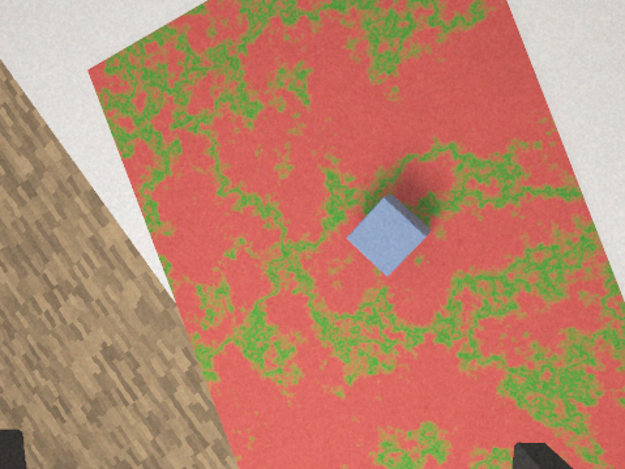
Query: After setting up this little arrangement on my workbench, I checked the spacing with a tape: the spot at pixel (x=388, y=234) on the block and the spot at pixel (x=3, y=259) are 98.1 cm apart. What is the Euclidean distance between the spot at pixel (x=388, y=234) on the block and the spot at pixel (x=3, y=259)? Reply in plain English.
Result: 98.1 cm, going by the figure you gave.
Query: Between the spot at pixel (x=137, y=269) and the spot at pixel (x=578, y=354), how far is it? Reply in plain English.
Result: 79.5 cm
